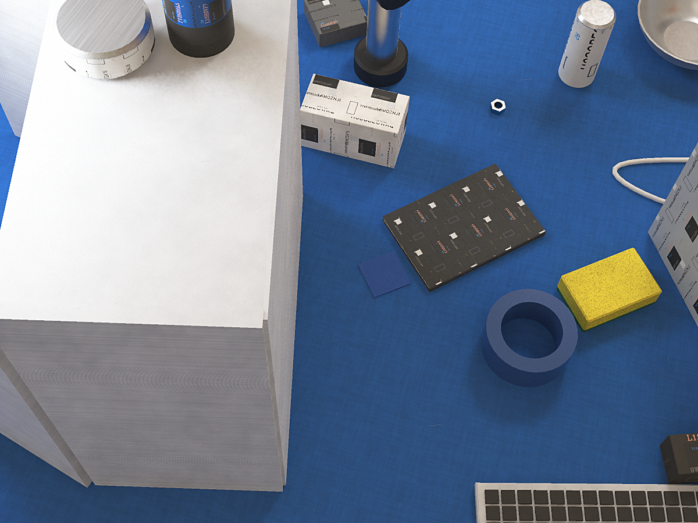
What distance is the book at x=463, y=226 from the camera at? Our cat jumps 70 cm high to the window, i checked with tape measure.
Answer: 136.3 cm or so.
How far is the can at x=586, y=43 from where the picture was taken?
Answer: Roughly 140.1 cm from the viewpoint.
